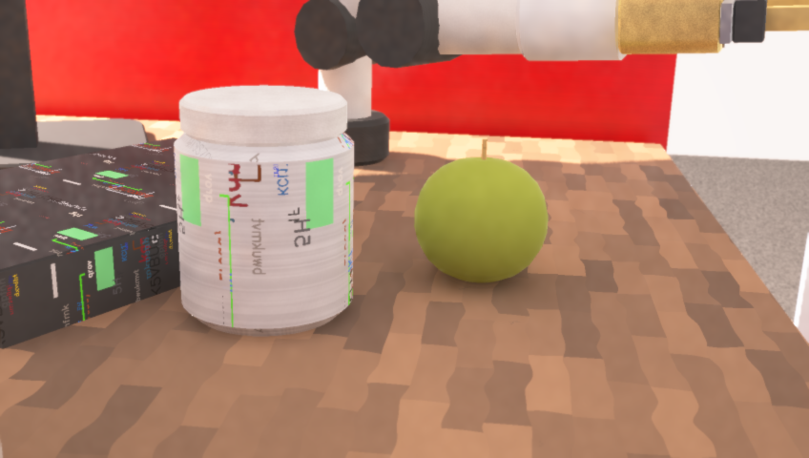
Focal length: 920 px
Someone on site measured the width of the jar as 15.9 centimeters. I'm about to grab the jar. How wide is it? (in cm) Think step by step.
Physical span = 15.9 cm (as stated)
So the width is 15.9 cm.
